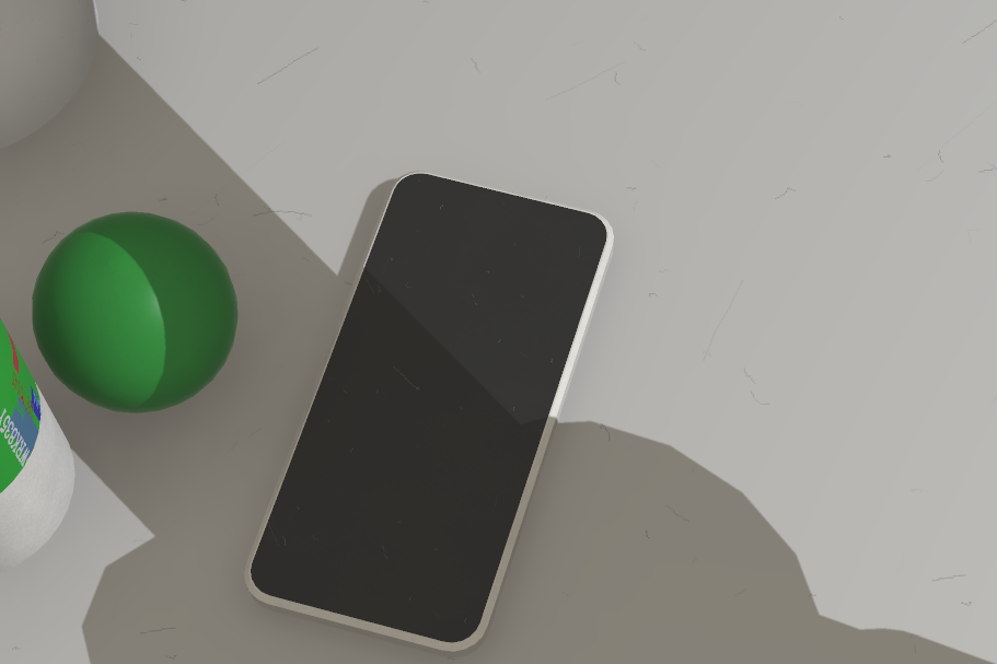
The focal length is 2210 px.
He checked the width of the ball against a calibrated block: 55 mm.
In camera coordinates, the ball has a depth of 592 mm.
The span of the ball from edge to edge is 55 mm.
